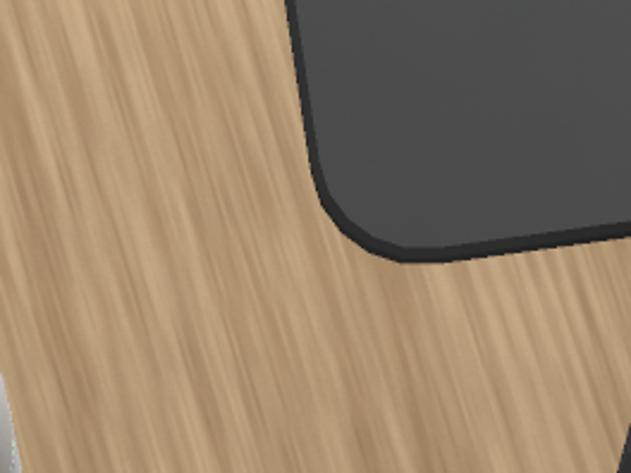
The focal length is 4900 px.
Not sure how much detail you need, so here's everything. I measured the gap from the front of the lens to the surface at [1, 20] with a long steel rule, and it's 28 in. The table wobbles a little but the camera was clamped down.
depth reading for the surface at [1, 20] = 28 in
